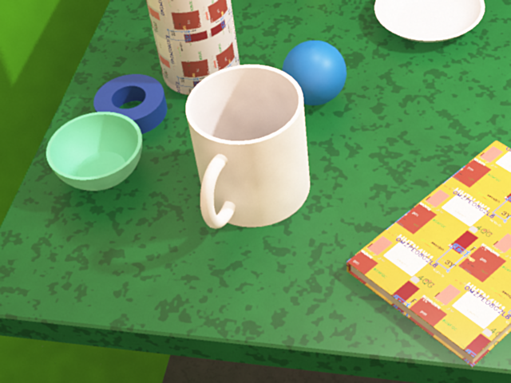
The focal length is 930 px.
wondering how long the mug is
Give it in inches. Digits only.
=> 5.1
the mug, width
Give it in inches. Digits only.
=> 3.4
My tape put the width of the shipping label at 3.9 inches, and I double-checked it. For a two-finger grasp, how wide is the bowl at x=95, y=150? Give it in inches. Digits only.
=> 3.2
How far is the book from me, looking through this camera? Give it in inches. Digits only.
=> 27.6
